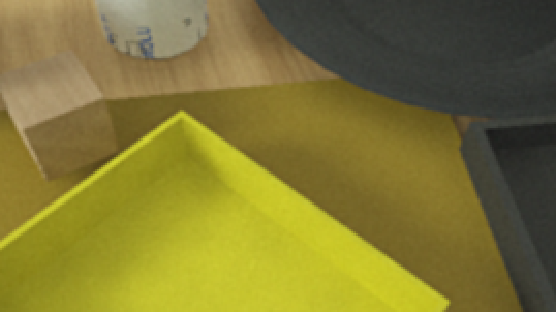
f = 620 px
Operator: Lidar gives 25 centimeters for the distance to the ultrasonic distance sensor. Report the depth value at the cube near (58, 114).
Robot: Roughly 25 centimeters.
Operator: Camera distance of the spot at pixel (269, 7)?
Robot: Approximately 32.3 centimeters.
